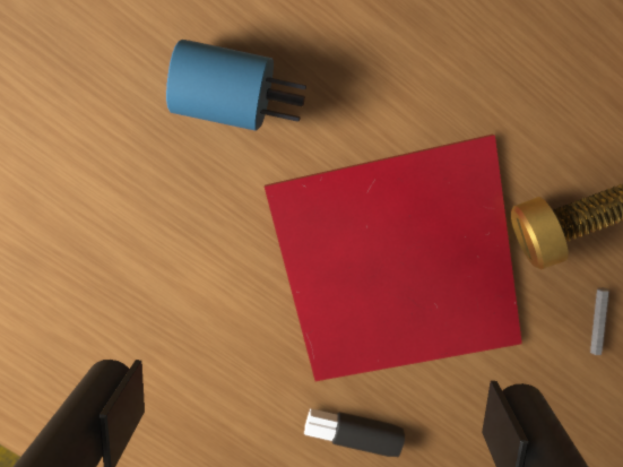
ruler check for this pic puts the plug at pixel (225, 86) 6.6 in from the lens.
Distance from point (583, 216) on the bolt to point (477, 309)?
Around 2.1 in

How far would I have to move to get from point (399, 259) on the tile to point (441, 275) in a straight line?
Around 0.7 in

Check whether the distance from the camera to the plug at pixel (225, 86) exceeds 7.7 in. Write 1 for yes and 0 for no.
0

